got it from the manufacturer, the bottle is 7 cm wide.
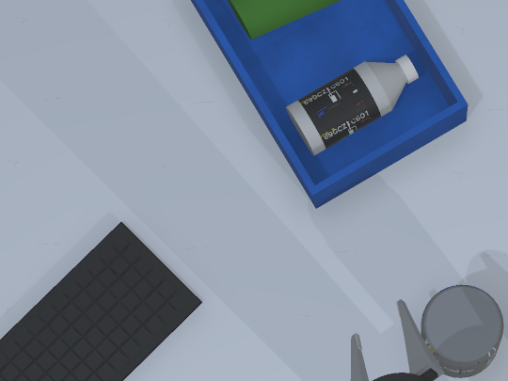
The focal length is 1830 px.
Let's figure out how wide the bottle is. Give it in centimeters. 7 cm.
